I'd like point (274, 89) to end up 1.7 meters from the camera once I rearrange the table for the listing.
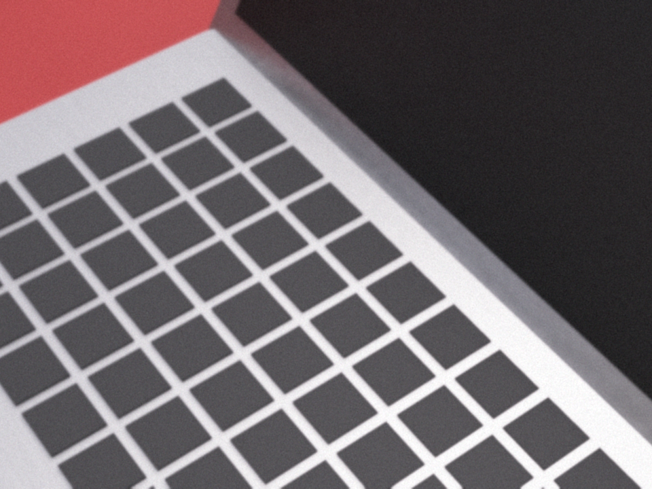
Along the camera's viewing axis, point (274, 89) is 0.42 meters out.
